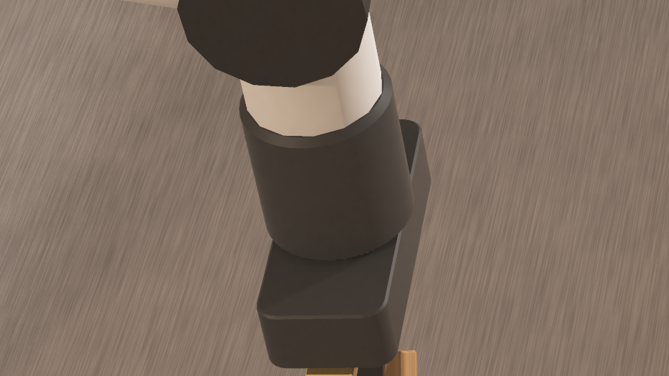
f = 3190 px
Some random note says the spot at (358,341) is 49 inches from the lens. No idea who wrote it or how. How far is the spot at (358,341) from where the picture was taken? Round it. 50 inches
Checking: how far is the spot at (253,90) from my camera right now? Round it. 49 inches
